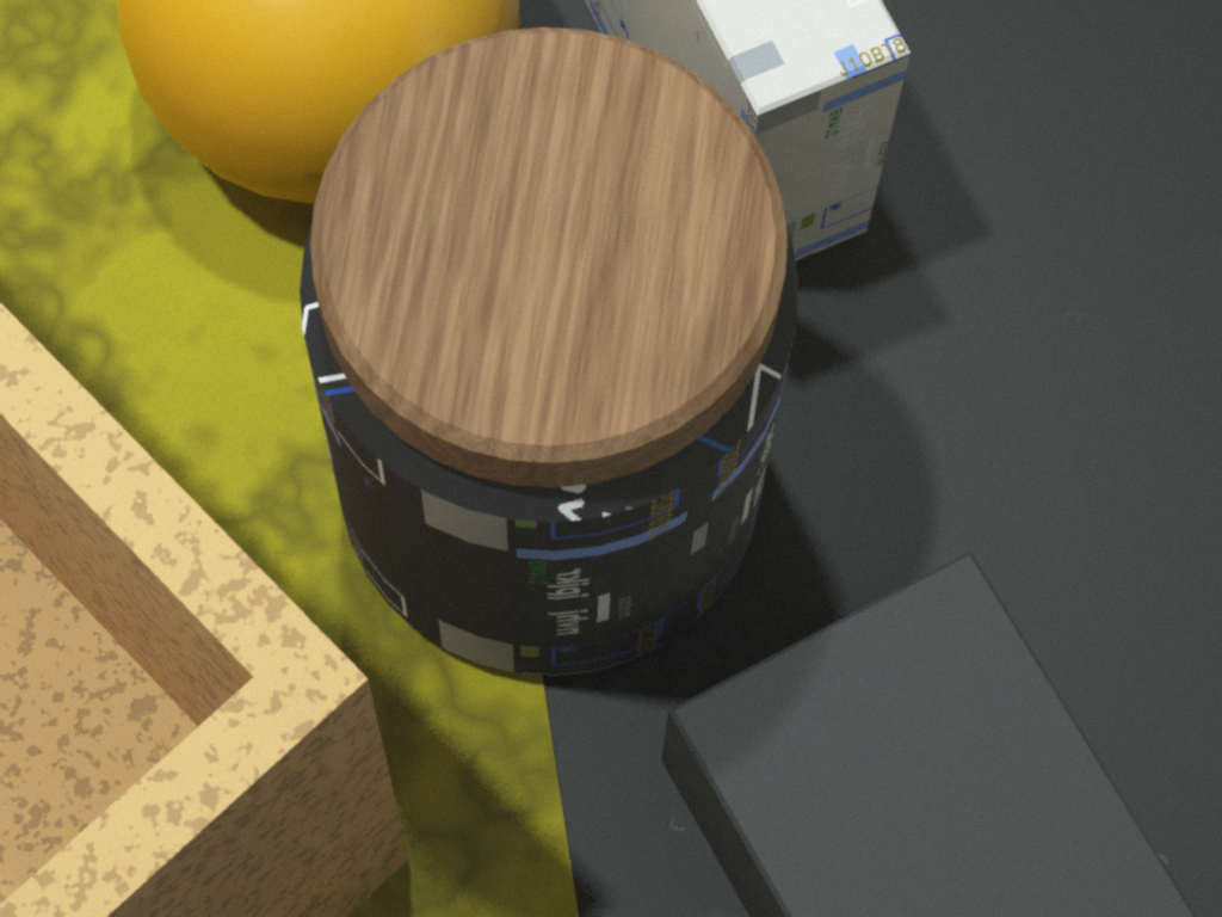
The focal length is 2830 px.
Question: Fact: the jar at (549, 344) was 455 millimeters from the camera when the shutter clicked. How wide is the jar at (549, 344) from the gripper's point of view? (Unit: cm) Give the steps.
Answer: Depth = 45.5 cm (from the question)
Endpoints: (301, 300), (781, 398)
Size in the image = sqrt((781 - 301)^2 + (398 - 300)^2) = 490 px
Actual size = depth * size in the image / focal length = 45.5 * 490 / 2830 = 7.9 cm
